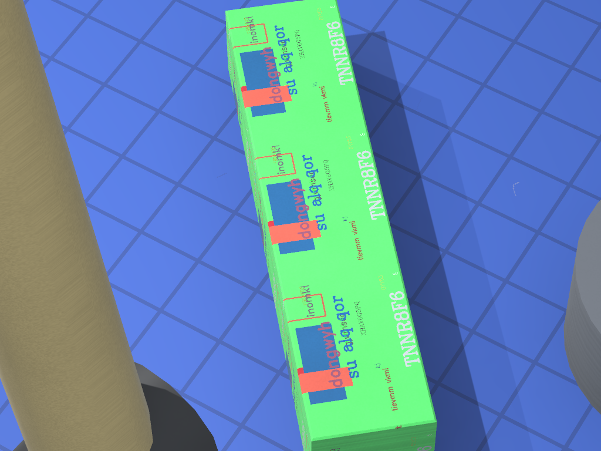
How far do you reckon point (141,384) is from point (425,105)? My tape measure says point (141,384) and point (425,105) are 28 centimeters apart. 28 centimeters
